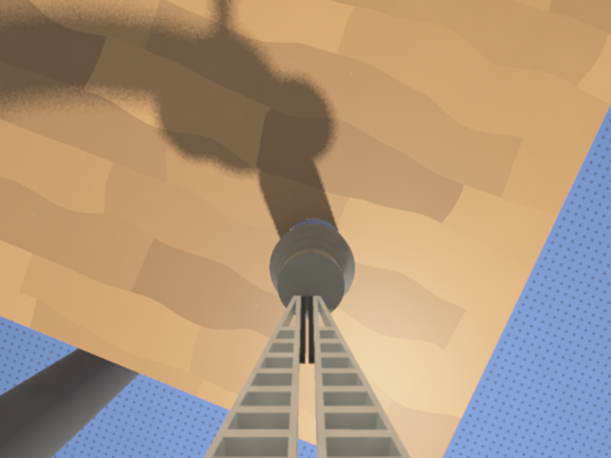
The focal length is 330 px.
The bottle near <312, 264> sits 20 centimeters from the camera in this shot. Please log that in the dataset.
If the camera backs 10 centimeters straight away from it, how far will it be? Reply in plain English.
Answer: Going by the figure you gave, it's 30 centimeters.
